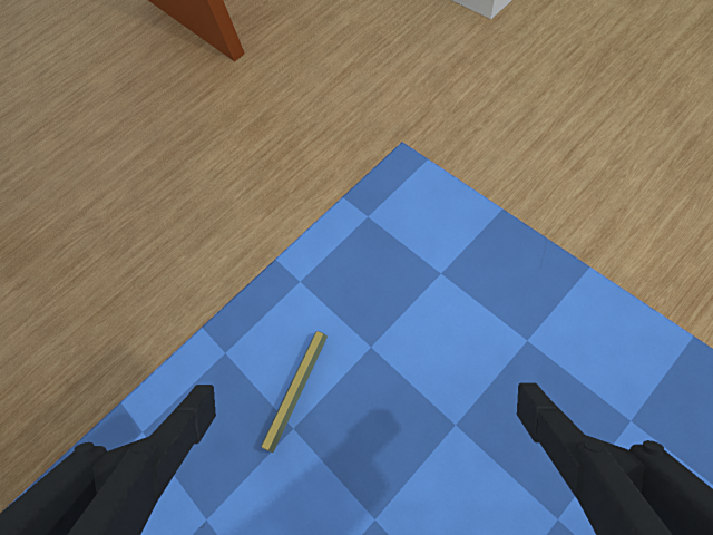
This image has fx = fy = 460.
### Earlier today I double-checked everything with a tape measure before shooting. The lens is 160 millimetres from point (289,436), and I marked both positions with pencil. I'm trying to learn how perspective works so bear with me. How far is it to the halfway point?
80 millimetres

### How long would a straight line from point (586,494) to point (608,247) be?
784 millimetres

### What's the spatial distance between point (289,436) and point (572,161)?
843 millimetres

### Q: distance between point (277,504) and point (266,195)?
791 millimetres

